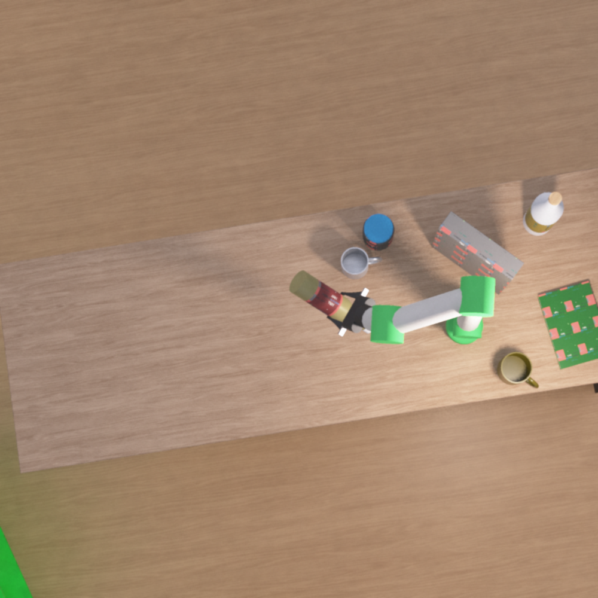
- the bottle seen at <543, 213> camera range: 3.06 metres.
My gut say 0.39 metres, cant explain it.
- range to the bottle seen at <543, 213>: 3.06 metres.
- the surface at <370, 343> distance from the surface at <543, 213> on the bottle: 0.56 metres.
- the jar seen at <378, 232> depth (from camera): 3.18 metres.
